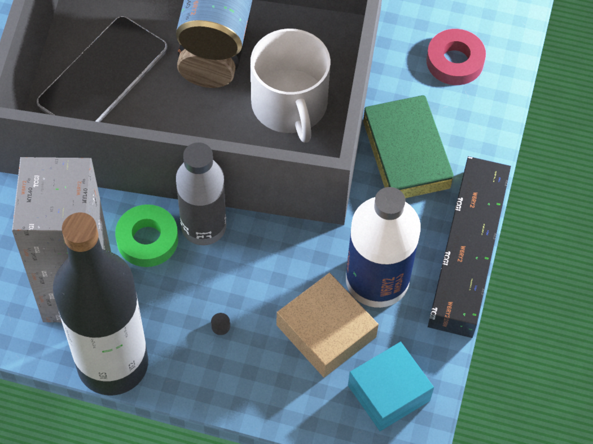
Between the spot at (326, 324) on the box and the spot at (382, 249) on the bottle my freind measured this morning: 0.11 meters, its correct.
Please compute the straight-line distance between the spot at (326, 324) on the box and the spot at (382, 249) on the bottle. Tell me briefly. Straight line: 0.11 meters.
